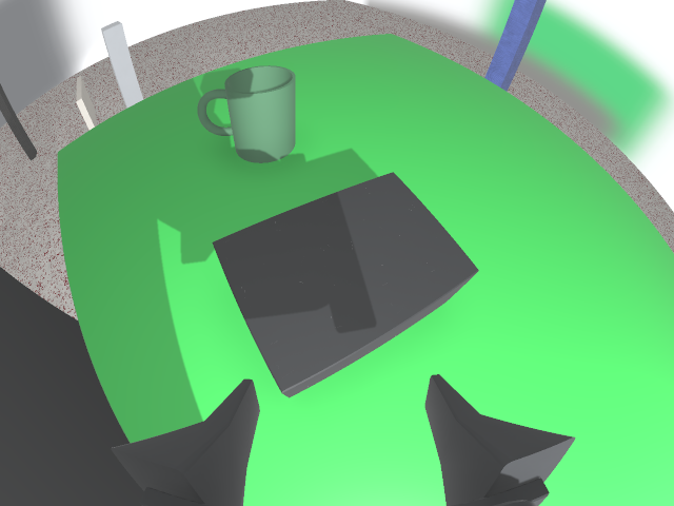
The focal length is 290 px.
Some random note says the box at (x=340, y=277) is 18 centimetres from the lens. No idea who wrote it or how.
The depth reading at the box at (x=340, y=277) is 16 centimetres.
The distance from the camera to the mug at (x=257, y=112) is 23 centimetres.
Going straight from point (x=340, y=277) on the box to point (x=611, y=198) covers 56 centimetres.
